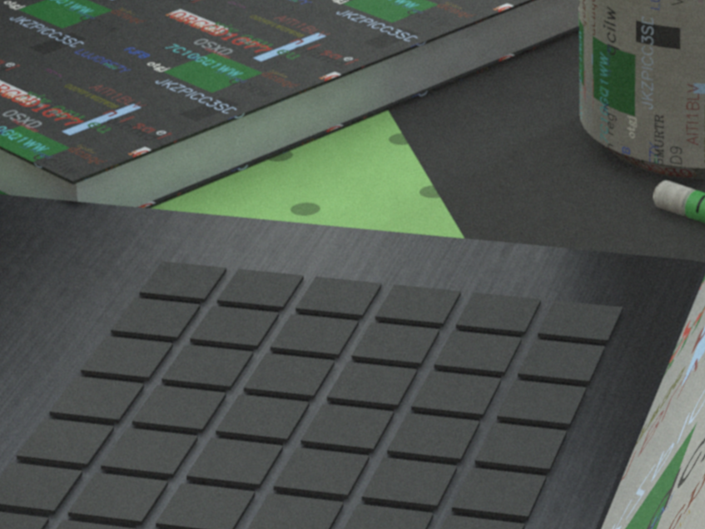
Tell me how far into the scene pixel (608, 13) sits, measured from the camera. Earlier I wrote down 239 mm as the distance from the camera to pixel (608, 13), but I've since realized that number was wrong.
773 mm.
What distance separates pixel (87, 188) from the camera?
Approximately 766 mm.
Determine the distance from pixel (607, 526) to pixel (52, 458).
My estimate is 125 mm.
